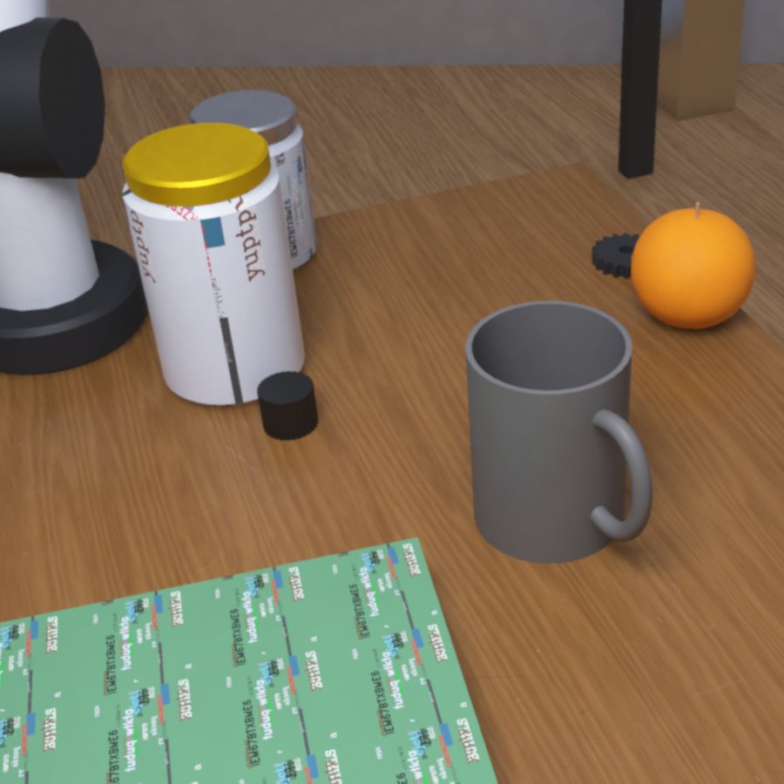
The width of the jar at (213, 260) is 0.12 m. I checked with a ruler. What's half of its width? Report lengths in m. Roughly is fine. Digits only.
0.06

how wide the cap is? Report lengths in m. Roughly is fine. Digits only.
0.05

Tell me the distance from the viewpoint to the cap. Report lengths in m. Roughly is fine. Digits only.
1.01

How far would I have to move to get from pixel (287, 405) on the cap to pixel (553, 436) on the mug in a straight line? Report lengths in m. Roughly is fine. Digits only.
0.27

